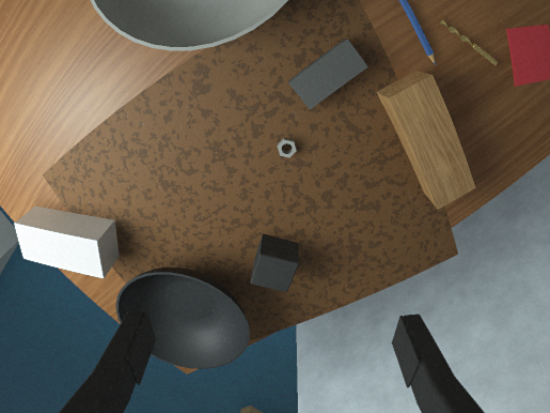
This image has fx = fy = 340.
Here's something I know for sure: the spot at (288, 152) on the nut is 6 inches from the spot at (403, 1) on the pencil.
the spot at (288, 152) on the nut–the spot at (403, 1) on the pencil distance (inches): 6
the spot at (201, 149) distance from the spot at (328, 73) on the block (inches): 5
